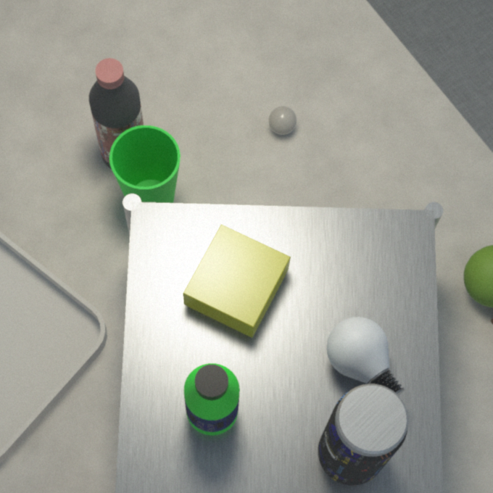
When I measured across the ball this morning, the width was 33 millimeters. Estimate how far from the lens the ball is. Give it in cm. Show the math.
Real span ≈ 3.3 cm, as given
Opposite edges: (268, 120), (296, 120)
Apparent span = 296 - 268 = 28 px
Focal length ≈ 1030 px
Distance = focal length * real span / apparent span = 1030 * 3.3 / 28 = 121.4 cm
